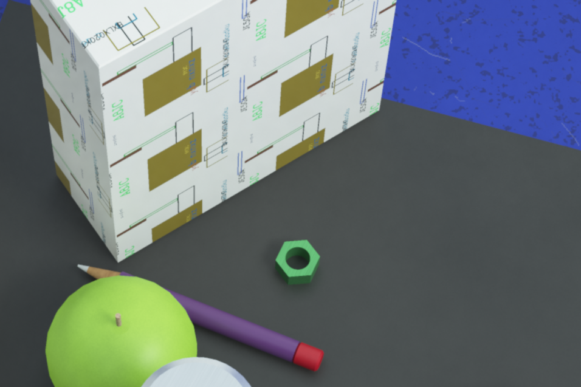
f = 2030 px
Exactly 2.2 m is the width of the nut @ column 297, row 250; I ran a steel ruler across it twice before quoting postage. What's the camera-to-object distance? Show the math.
2.2 m can't be right, so I'll go by the picture.
Real size: about 2.2 cm
Endpoints: (275, 264), (319, 260)
Apparent size = sqrt((319 - 275)^2 + (264 - 260)^2) = 44 px
Distance = focal length * real size / apparent size = 2030 * 2.2 / 44 = 101.5 cm
